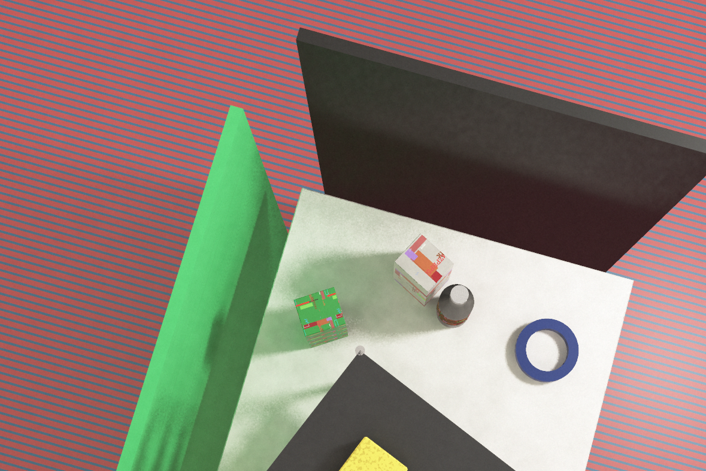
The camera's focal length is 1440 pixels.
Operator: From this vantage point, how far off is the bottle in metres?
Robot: 2.4 metres
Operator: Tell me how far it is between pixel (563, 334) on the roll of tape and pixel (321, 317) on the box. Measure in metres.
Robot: 0.46 metres
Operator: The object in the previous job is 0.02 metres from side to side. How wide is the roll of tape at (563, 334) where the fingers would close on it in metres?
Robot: 0.11 metres
